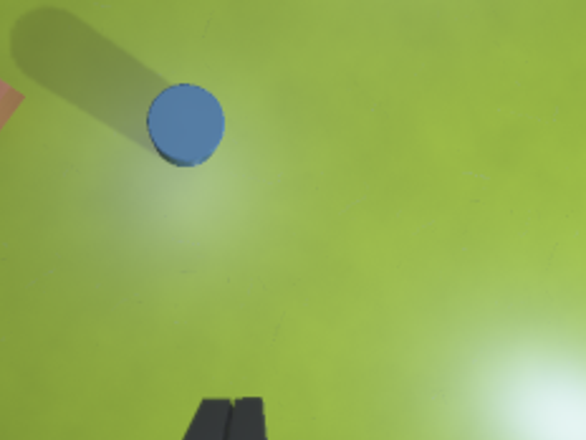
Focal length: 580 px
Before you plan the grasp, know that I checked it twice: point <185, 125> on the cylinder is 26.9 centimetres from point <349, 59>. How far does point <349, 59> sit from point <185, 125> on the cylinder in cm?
26.9 centimetres
